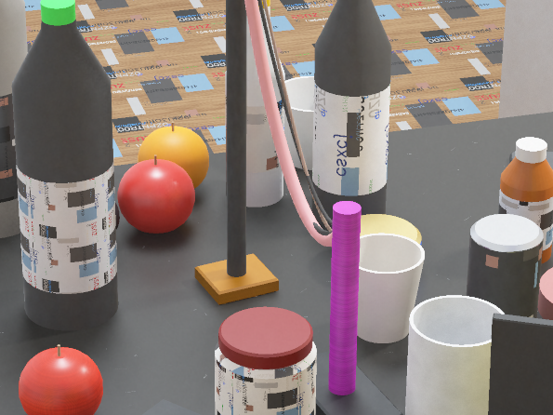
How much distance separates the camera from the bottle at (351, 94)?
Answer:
2.07 m
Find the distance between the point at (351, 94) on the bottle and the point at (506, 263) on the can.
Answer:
0.28 m
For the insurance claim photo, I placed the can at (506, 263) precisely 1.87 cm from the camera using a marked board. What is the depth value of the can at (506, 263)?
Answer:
About 1.87 m, going by the photo. Is 1.87 cm a typo?
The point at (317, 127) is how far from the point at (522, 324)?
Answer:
0.57 m
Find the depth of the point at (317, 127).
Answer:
2.11 m
